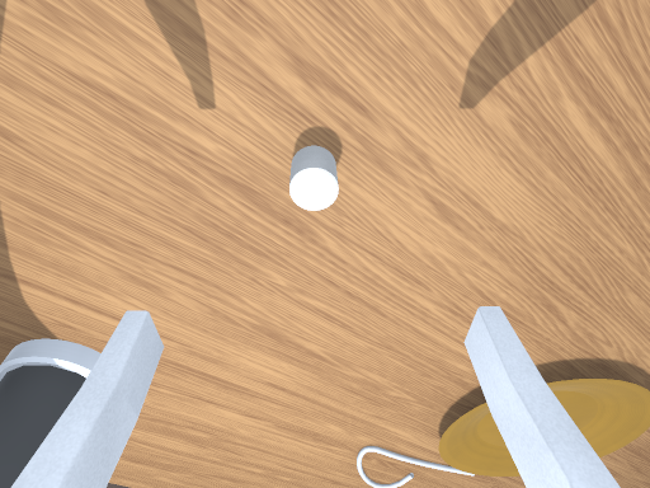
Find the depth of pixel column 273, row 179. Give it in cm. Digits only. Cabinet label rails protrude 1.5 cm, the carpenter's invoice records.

22

